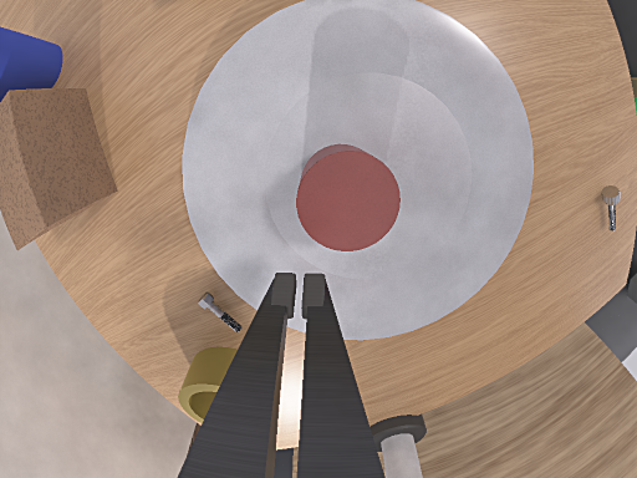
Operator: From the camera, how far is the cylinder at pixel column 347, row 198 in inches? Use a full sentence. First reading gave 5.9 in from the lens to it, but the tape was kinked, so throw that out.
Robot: The depth at the cylinder at pixel column 347, row 198 is 5.4 in.
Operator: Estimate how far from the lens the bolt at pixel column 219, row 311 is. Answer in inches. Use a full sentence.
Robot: Relative to the camera, the bolt at pixel column 219, row 311 sits at a depth of 8.5 in.
